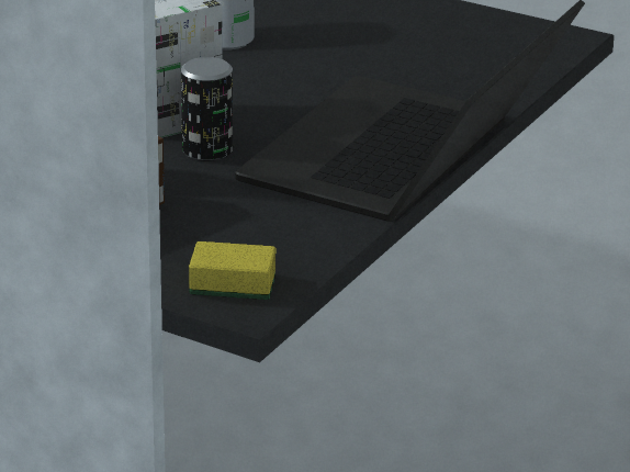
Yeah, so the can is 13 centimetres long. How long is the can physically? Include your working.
True size = 13.0 cm (from the question)
So the length is 13.0 cm.
